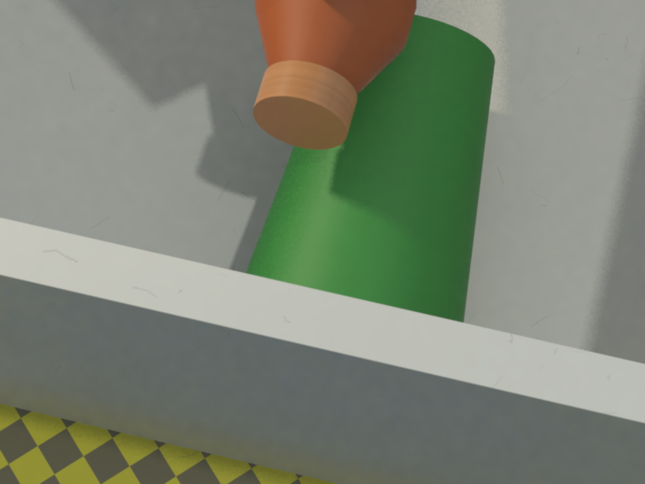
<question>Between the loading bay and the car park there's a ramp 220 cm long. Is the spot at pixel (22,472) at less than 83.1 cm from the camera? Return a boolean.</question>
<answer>true</answer>
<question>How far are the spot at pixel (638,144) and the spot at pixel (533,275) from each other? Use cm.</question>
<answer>roughly 6.1 cm</answer>
